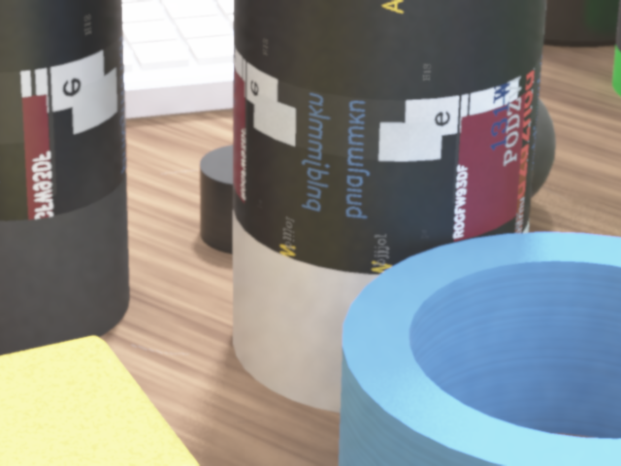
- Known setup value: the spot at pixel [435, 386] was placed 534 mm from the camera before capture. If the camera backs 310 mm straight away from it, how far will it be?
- 844 mm
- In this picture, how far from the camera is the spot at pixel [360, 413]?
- 537 mm
